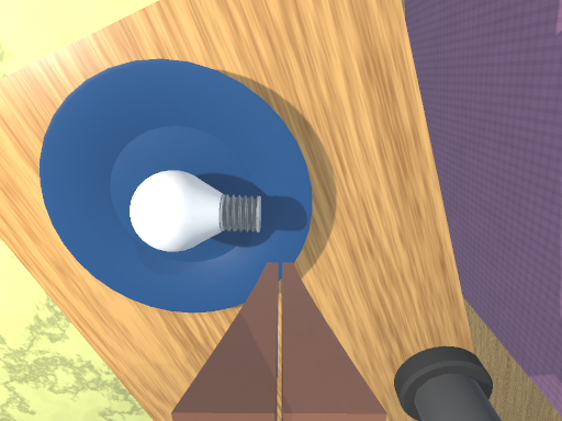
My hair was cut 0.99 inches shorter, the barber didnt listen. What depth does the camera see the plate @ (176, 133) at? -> 8.9 inches
